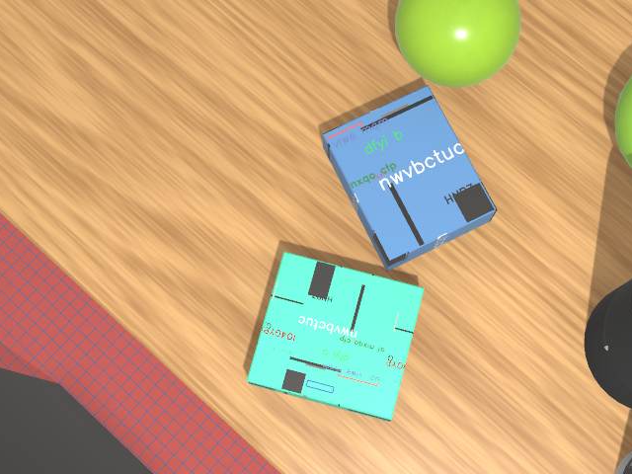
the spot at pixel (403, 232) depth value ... 516 millimeters.
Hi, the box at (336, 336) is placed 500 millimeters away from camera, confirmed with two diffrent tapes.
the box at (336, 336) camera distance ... 500 millimeters.
